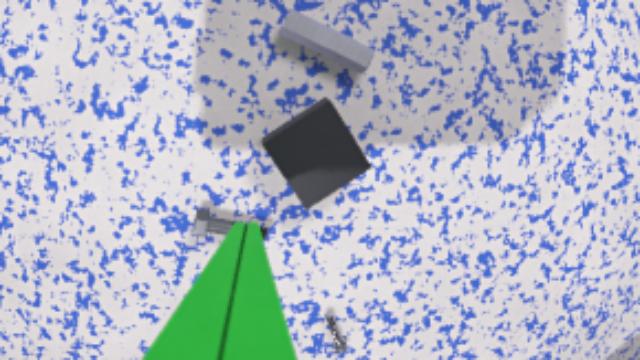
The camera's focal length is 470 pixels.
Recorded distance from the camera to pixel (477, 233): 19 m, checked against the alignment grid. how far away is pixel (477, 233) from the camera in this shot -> I think there's been a mix-up: it looks like 18.8 centimetres, not 19 m.
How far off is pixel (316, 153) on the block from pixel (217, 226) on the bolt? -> 4.5 centimetres
